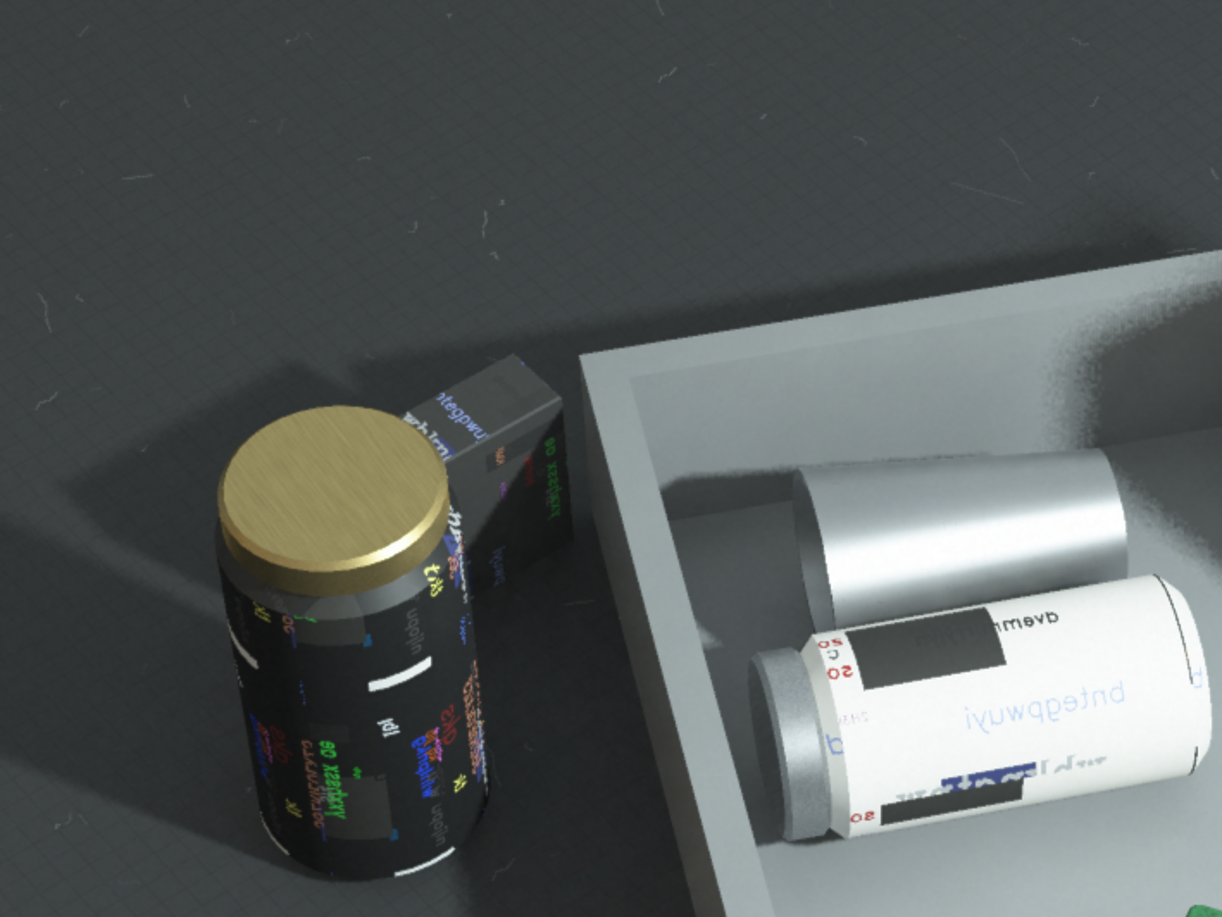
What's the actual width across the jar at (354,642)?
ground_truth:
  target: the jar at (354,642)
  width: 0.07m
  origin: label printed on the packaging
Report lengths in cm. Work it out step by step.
Physical size = 7.0 cm (as stated)
Answer: 7.0 cm
